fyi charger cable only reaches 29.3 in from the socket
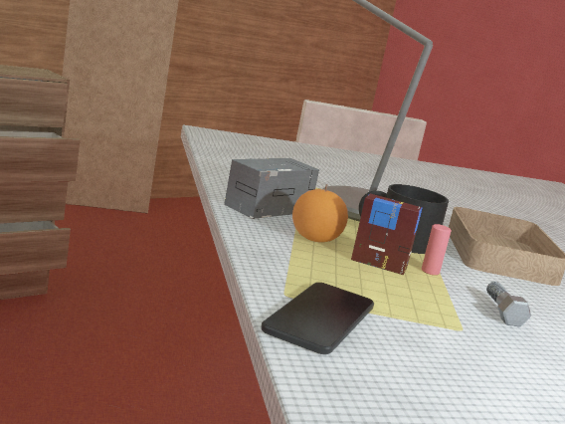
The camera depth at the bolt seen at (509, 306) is 31.1 in.
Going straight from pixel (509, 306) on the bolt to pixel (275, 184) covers 15.1 in.
